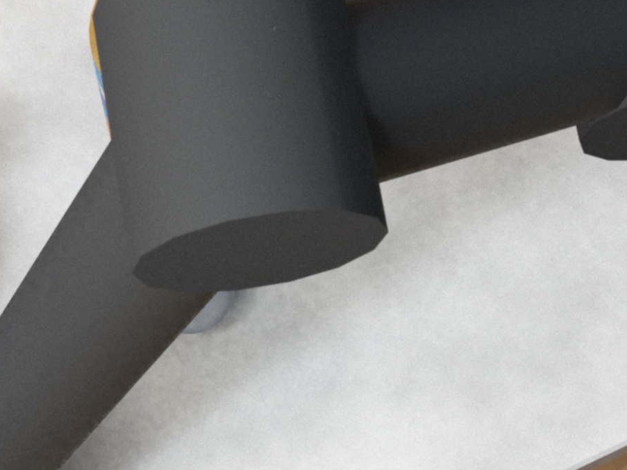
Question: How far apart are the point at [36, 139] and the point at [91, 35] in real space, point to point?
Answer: 11 cm

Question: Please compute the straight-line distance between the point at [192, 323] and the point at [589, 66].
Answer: 44 cm

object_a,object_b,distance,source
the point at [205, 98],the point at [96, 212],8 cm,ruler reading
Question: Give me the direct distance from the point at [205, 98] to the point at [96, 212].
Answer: 8 cm

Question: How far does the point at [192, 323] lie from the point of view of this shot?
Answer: 102 cm

